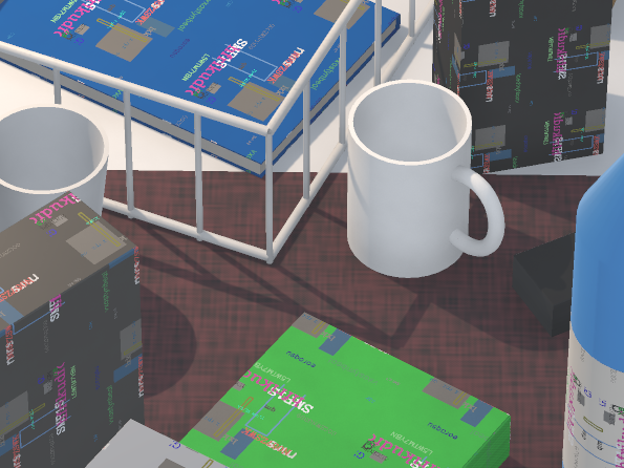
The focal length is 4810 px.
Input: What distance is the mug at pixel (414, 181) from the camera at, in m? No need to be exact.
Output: 2.9 m
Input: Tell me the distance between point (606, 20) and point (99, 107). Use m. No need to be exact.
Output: 0.3 m
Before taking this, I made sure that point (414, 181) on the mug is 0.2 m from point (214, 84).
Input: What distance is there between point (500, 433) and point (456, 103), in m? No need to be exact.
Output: 0.2 m
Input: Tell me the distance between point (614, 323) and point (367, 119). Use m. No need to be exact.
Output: 0.3 m
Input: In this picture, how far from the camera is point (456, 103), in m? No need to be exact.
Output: 2.8 m
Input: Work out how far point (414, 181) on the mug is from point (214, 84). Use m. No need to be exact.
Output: 0.2 m
